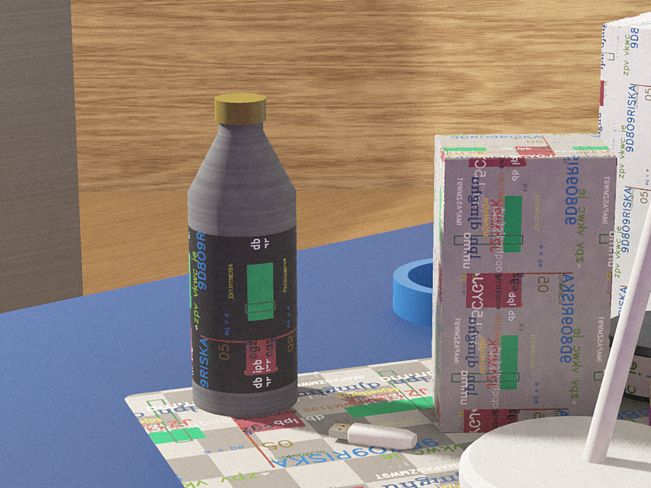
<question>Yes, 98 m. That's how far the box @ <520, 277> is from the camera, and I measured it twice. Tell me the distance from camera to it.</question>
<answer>That 98 m doesn't fit this picture. I'd estimate 98 centimeters.</answer>
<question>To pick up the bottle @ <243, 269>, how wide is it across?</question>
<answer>~6.3 centimeters</answer>
